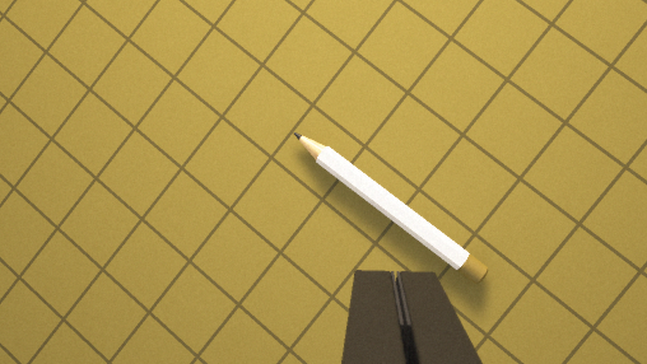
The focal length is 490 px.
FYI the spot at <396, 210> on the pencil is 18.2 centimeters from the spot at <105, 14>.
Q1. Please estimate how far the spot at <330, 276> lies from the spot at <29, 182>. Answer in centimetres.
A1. 16.5 centimeters

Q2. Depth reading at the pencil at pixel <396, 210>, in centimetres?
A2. The camera is 22.2 centimeters from the pencil at pixel <396, 210>.

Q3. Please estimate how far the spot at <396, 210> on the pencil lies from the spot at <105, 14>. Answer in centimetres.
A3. It comes to 18.2 centimeters.

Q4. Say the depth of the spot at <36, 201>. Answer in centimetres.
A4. The camera is 26.6 centimeters from the spot at <36, 201>.

